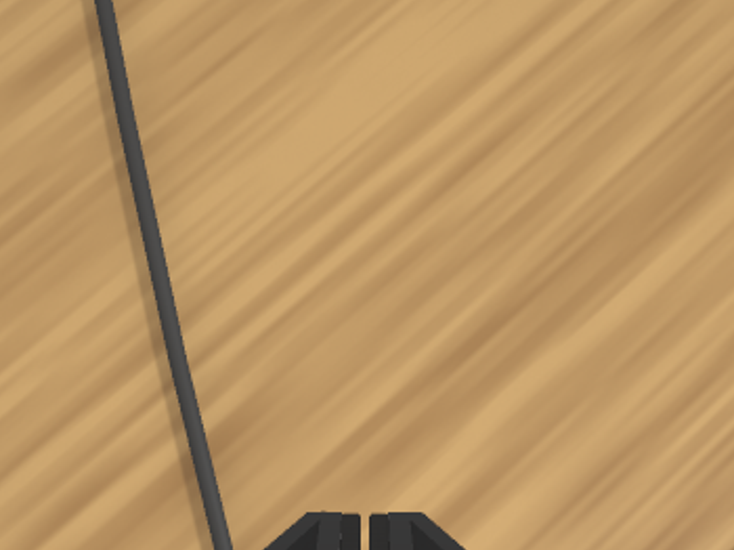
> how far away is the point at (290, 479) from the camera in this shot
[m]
0.217
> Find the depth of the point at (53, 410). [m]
0.214
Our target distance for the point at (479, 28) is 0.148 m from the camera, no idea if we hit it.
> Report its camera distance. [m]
0.238
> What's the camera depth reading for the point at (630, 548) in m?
0.223
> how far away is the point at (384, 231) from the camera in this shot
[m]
0.228
